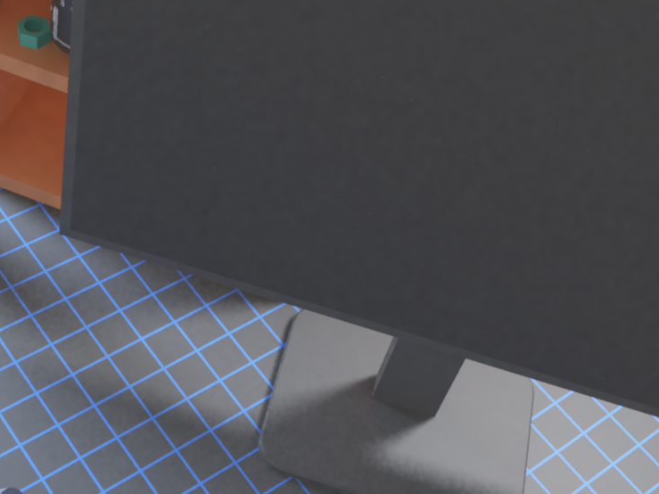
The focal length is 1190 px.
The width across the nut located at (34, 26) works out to 27 mm.
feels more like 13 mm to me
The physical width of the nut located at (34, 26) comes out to 27 mm.
